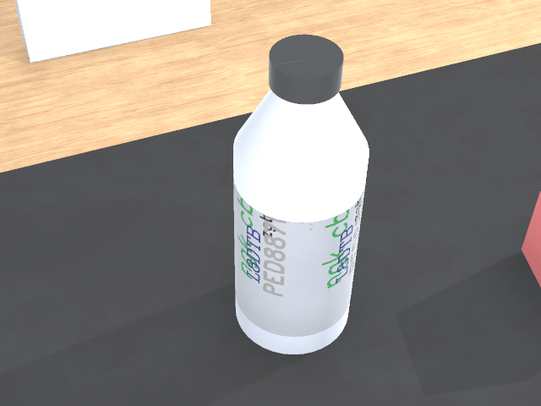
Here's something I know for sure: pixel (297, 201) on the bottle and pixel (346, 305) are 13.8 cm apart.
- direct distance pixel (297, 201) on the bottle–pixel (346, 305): 13.8 cm
